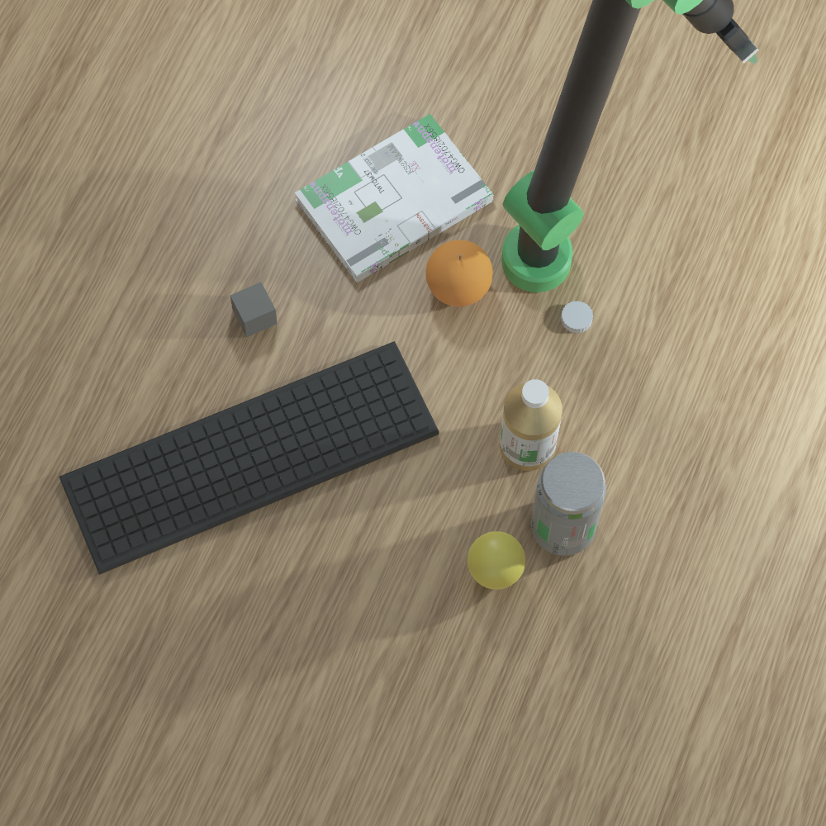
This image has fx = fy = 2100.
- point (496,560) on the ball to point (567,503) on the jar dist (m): 0.12
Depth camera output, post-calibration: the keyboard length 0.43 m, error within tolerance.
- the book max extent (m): 0.21
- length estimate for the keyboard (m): 0.43
